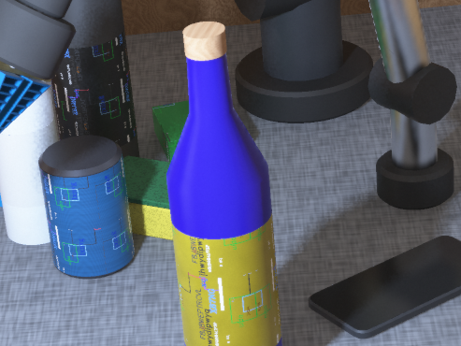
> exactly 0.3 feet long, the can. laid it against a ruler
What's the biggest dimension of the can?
0.3 feet
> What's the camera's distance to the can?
3.6 feet
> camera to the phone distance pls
3.5 feet
